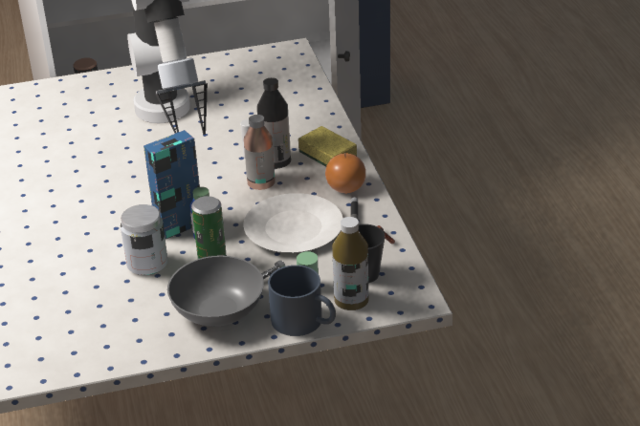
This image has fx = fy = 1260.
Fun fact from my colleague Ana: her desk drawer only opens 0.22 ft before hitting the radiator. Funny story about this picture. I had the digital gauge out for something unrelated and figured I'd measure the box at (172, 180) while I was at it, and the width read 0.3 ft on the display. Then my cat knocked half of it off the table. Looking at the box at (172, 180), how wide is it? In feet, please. 0.3 ft
